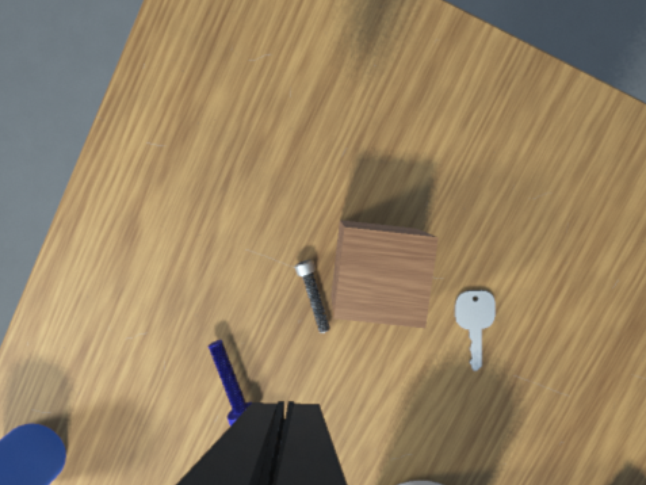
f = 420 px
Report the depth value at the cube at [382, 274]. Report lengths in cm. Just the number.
22.2
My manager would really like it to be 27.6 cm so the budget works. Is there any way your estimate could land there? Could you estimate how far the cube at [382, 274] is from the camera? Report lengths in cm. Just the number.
22.2
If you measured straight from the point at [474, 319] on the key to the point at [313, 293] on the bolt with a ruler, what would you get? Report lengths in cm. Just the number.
10.6
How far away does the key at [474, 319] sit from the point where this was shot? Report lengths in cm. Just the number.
27.3
